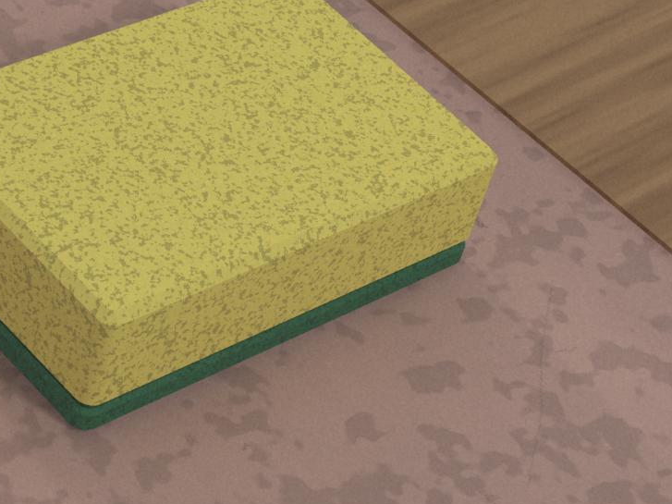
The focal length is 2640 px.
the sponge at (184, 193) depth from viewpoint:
52cm.
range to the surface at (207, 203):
52cm.
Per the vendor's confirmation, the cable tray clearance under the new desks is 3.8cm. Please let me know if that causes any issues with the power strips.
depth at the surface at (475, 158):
55cm.
